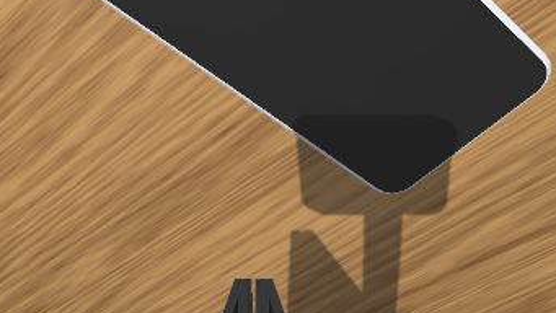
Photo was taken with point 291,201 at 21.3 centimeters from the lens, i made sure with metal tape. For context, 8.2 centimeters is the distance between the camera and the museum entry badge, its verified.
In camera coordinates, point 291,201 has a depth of 21.3 centimeters.
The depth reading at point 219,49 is 16.3 centimeters.
